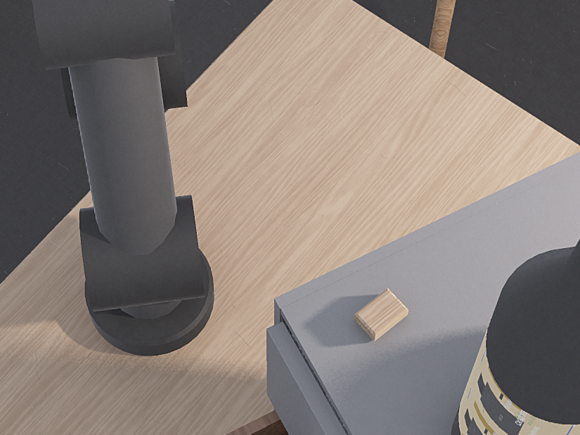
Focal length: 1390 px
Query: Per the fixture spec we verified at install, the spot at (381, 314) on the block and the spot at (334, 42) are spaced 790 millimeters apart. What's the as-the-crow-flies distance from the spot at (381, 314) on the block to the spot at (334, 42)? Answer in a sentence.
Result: That's given as 790 millimeters.
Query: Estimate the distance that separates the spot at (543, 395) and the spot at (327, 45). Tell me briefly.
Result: Straight line: 988 millimeters.
